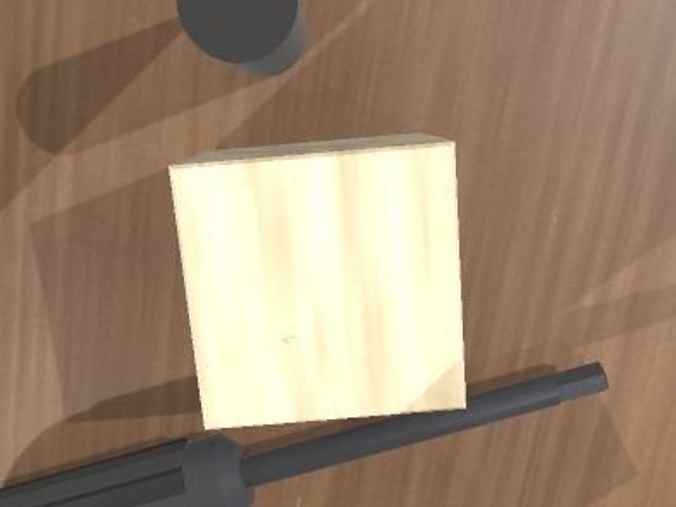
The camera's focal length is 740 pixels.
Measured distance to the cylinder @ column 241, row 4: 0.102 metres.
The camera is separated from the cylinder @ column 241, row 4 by 0.102 metres.
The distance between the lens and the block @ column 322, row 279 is 0.112 metres.
